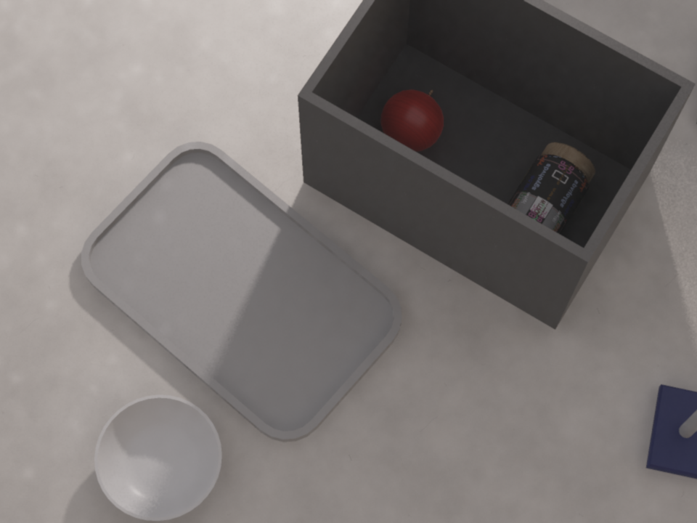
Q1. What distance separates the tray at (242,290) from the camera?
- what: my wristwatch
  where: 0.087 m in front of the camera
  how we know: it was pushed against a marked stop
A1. 1.57 m

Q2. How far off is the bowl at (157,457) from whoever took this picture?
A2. 1.52 m

